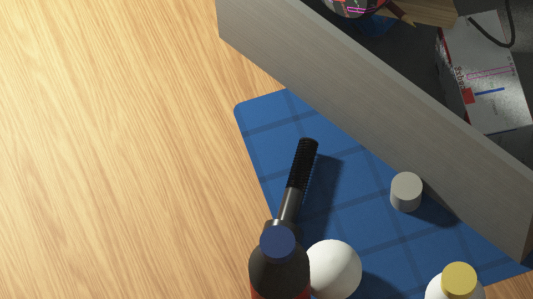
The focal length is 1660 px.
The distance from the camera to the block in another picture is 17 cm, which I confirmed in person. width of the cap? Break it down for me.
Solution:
Depth: about 155.9 cm
Edges: (390, 190), (421, 193)
Apparent span = sqrt((421 - 390)^2 + (193 - 190)^2) = 31 px
Physical span = depth * apparent span / focal length = 155.9 * 31 / 1660 = 2.9 cm
